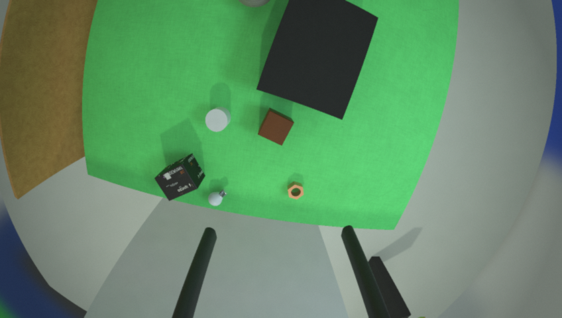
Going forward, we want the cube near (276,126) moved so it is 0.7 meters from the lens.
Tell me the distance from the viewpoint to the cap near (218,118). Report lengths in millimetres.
approx. 282 millimetres

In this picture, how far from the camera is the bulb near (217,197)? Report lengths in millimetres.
approx. 337 millimetres

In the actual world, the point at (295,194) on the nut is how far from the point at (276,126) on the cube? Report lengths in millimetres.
approx. 134 millimetres

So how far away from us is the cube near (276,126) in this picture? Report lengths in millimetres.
approx. 283 millimetres

